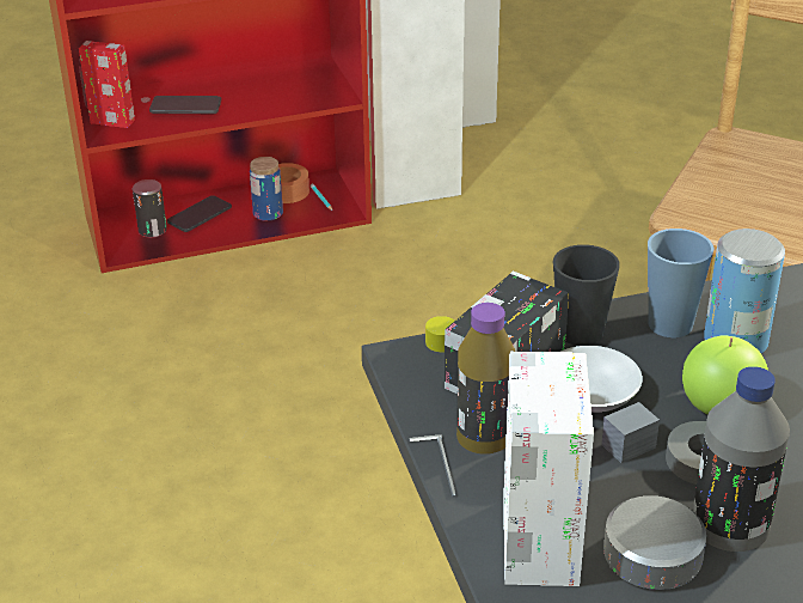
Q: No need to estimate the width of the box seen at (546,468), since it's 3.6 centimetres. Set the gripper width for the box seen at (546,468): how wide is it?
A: 3.6 centimetres.
